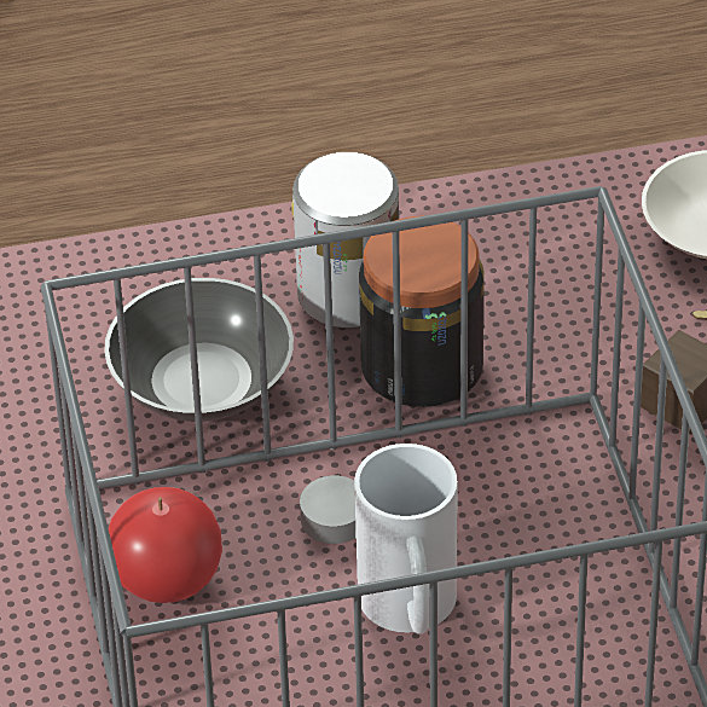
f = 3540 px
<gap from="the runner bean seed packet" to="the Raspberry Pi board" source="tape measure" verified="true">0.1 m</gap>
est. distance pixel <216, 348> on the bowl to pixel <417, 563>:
0.3 m
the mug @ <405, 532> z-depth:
2.3 m
